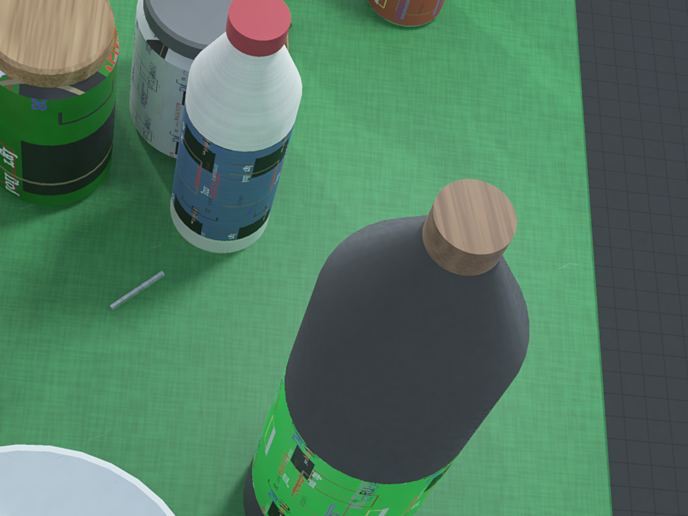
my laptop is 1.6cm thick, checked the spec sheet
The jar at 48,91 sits 69cm from the camera.
